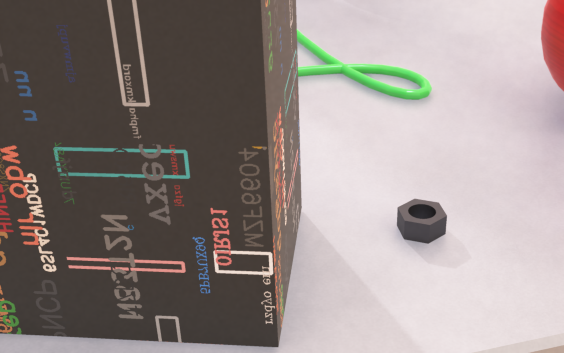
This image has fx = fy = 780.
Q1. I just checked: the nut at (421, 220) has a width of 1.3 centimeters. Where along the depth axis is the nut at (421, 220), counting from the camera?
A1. 20.5 centimeters from the camera.

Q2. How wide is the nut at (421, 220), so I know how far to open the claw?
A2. 1.3 centimeters wide.

